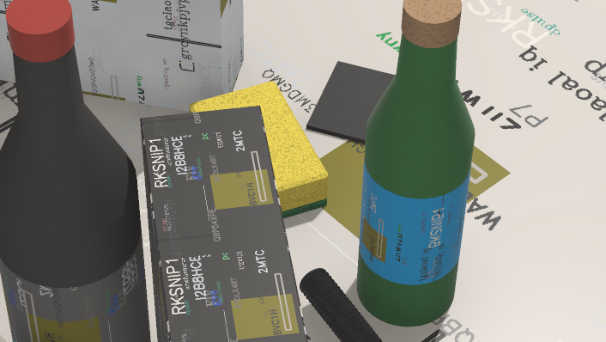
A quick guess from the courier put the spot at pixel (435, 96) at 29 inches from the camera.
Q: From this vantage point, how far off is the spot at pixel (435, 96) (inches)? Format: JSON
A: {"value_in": 35.4}
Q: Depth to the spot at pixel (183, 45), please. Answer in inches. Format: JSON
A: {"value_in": 43.2}
